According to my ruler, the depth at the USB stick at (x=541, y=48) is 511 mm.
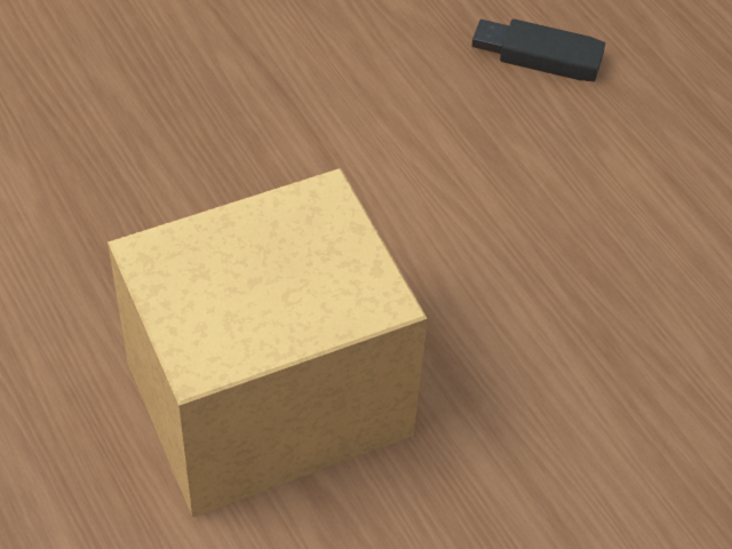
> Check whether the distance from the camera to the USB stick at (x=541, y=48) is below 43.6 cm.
no
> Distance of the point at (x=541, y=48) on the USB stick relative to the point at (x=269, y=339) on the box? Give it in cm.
Straight line: 18.7 cm.
